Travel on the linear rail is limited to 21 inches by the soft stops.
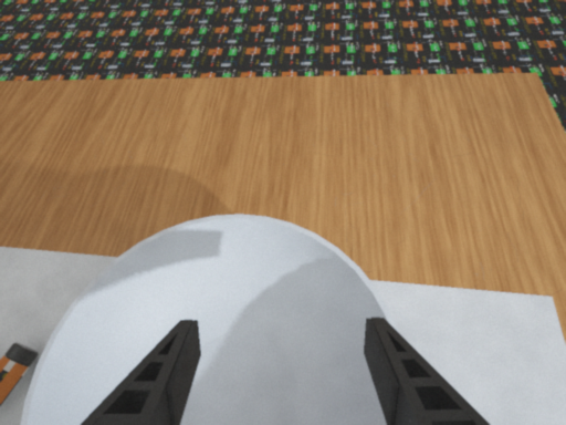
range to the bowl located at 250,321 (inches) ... 9
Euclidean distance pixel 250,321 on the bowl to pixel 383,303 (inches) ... 4
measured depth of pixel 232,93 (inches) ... 14
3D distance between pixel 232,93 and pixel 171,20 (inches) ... 69
